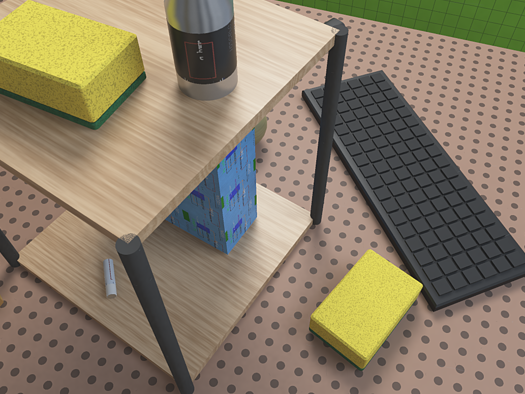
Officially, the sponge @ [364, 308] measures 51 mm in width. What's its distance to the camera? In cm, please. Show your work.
Actual size = 5.1 cm (from the question)
Endpoints: (336, 286), (393, 329)
Size in pixels = √((393 − 336)² + (329 − 286)²) = 71 px
Focal length ≈ 520 px
Distance from the camera = focal length × actual size / size in pixels = 520 × 5.1 / 71 = 37.4 cm
